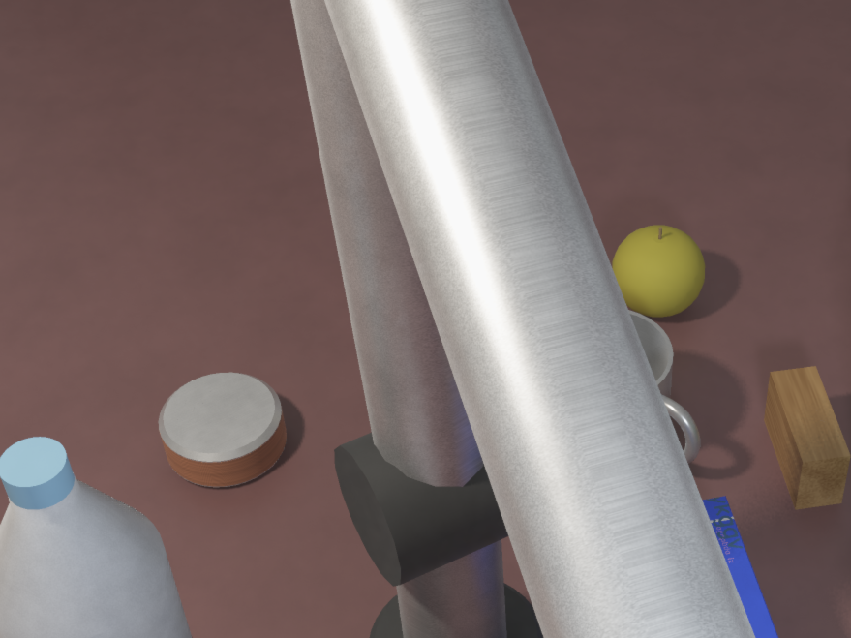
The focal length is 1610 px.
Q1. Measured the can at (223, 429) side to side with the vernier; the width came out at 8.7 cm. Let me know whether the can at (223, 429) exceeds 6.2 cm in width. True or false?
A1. True

